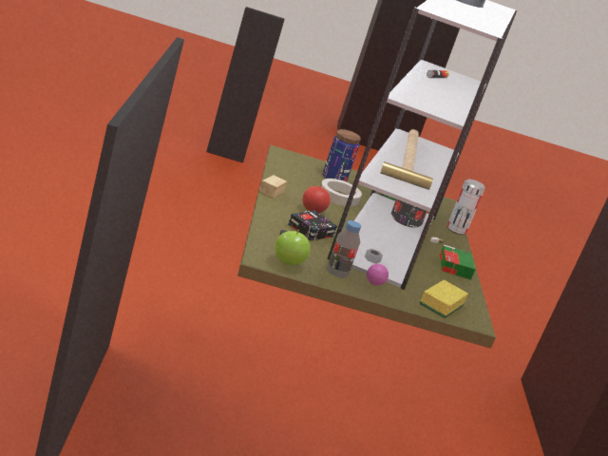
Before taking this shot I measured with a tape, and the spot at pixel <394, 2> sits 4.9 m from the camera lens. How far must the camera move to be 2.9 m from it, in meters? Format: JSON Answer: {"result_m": 2}
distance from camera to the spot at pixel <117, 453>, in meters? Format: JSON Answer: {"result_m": 2.37}
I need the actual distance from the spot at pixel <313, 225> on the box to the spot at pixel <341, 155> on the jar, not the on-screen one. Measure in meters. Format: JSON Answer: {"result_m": 0.37}
